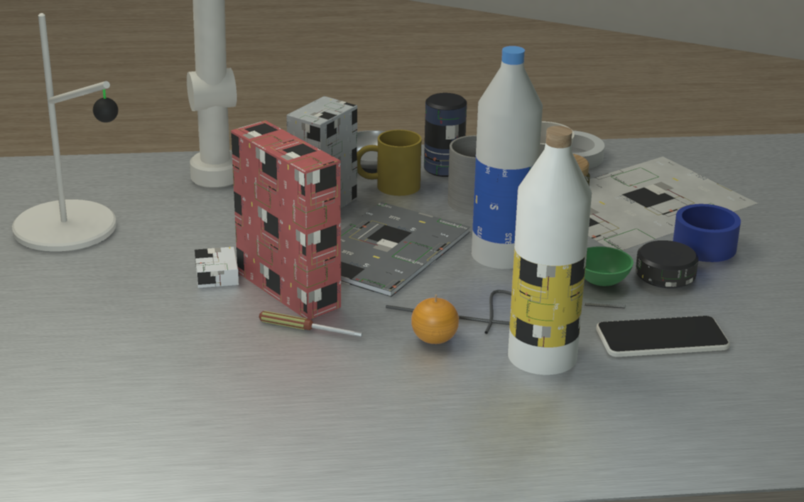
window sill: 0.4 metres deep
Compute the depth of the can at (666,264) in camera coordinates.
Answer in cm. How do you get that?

True size: about 8.4 cm
Endpoints: (635, 264), (697, 264)
Apparent size = 697 - 635 = 62 px
Focal length: about 1400 px
Distance = focal length * true size / apparent size = 1400 * 8.4 / 62 = 189.7 cm
